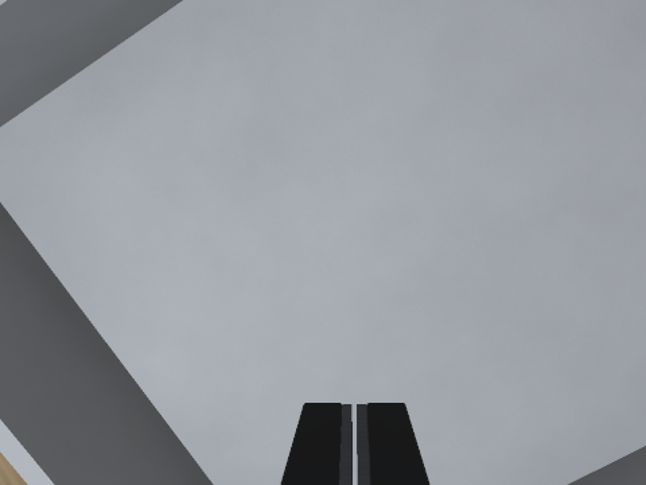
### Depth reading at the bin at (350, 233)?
213 mm.

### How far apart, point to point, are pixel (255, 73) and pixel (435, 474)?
197 mm.

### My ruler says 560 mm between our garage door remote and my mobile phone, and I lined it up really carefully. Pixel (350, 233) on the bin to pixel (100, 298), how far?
114 mm.

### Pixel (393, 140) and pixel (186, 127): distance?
85 mm.

